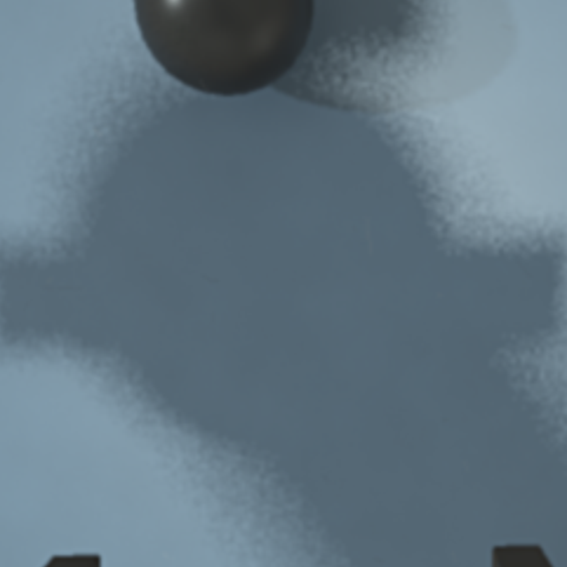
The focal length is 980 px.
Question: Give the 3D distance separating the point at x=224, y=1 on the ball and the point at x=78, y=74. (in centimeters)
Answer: 6.3 cm

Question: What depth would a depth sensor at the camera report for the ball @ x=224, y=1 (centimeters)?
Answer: 22.1 cm

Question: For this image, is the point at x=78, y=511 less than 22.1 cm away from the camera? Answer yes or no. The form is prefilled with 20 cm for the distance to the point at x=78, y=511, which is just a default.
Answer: no

